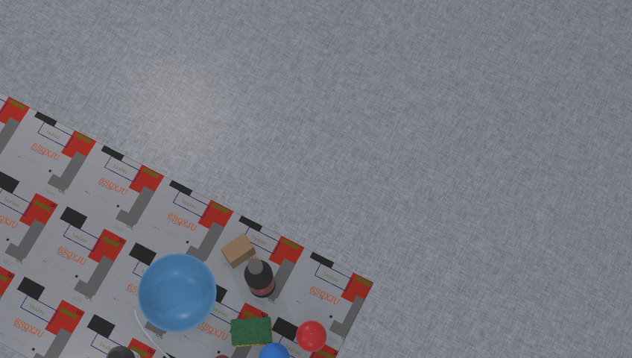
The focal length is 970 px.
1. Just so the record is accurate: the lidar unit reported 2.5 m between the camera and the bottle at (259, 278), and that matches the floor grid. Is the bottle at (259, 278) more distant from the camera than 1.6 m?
yes
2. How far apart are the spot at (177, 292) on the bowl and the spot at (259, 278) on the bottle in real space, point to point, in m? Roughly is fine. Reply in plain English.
A straight line from the spot at (177, 292) on the bowl to the spot at (259, 278) on the bottle would be 0.3 m long.
